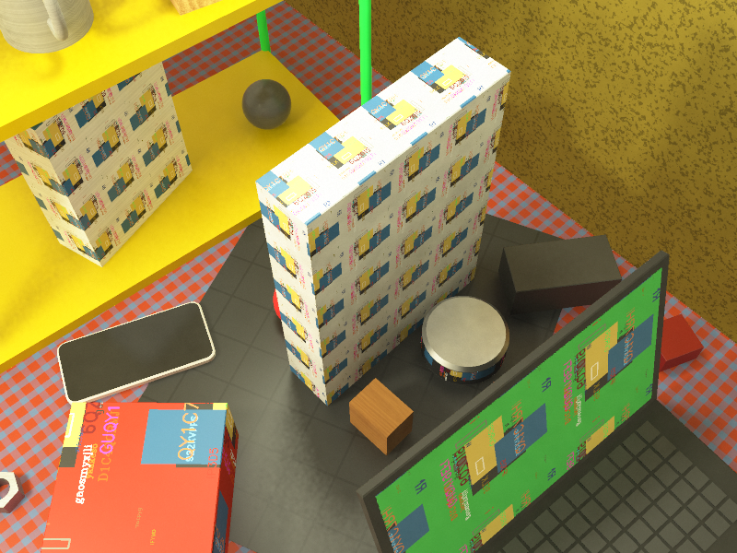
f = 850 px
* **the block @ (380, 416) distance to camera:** 766 mm
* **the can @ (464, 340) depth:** 818 mm
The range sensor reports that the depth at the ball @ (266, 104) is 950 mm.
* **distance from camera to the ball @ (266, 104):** 950 mm
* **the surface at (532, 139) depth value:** 1258 mm
